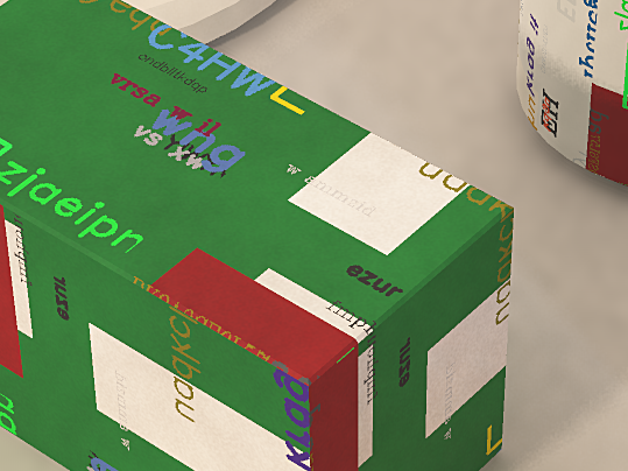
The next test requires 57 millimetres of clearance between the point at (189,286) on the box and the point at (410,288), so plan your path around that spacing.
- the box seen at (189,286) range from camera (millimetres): 555
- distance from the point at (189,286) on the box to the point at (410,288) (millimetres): 43
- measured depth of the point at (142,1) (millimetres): 708
